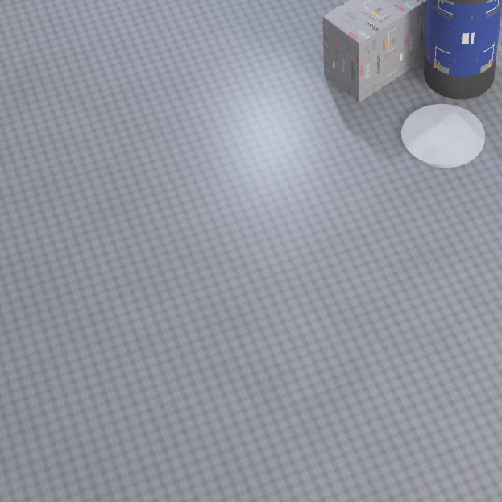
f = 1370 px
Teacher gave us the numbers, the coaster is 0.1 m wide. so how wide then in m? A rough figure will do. 0.1 m
